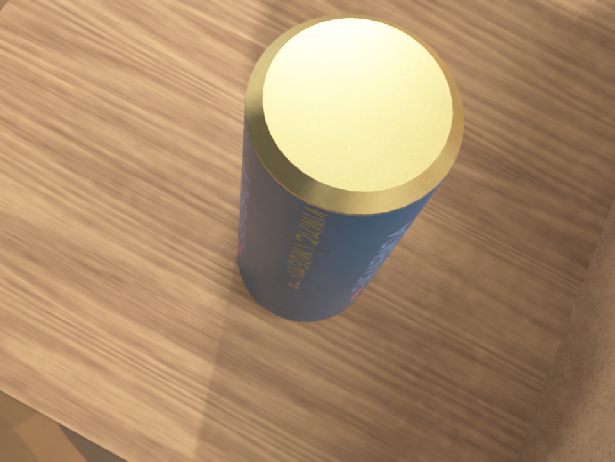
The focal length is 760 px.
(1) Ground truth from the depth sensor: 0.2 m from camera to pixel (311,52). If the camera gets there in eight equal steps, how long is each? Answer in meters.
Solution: 0.025 m
